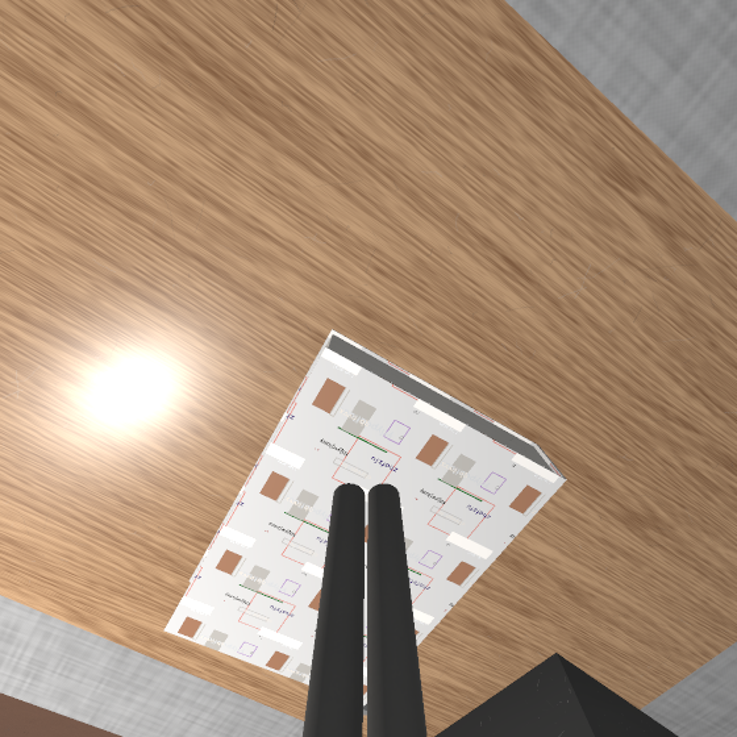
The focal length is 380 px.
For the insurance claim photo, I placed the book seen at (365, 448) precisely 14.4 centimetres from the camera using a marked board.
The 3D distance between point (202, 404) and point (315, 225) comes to 9.1 centimetres.
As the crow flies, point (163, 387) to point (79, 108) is 10.4 centimetres.
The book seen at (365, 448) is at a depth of 14.4 centimetres.
